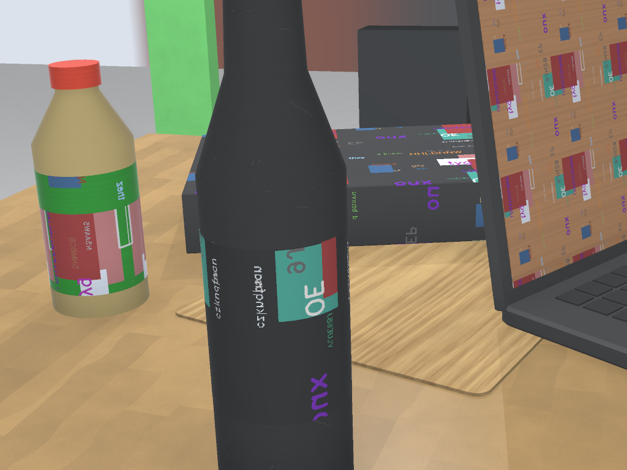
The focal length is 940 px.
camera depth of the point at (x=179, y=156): 0.96 m
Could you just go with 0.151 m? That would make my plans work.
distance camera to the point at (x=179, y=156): 0.96 m
